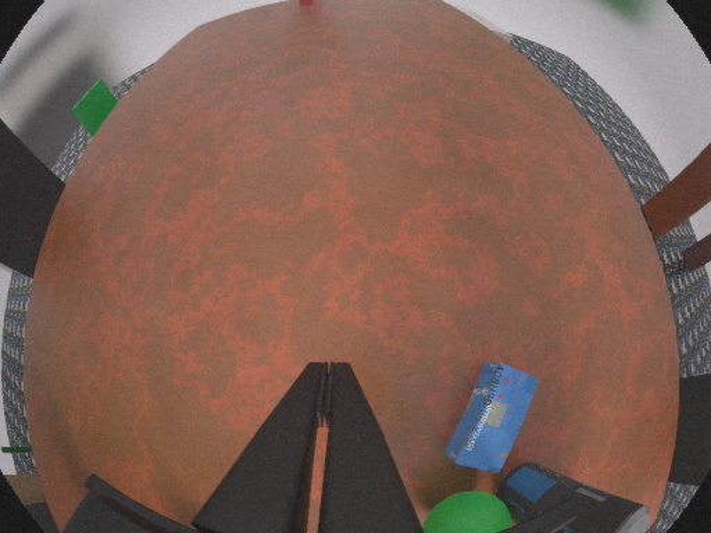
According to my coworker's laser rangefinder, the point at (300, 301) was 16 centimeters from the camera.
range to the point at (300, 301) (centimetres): 16
